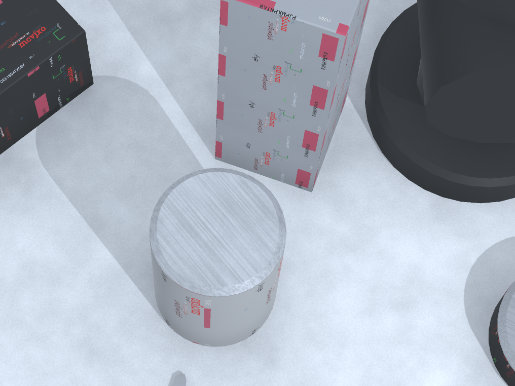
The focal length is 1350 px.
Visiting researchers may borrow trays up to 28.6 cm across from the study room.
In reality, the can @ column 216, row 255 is 7.1 cm wide.
